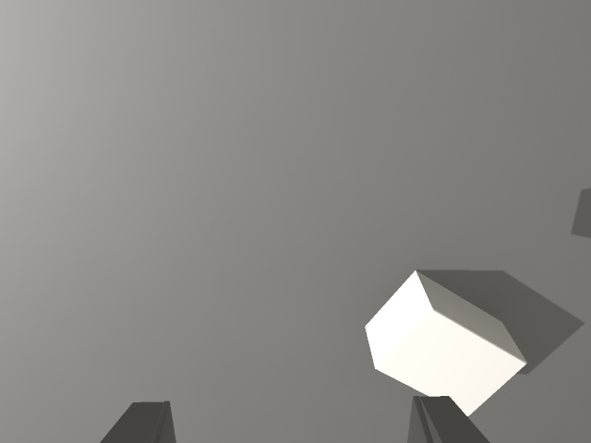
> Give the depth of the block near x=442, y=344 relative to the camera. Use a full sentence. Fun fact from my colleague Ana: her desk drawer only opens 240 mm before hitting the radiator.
Measured from the camera, the block near x=442, y=344 is 202 mm away.
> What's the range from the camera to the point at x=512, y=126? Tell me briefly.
The depth at the point at x=512, y=126 is 191 mm.
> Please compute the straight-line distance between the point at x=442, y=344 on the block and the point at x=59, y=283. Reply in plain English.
Straight-line distance, the point at x=442, y=344 on the block to the point at x=59, y=283: 159 mm.
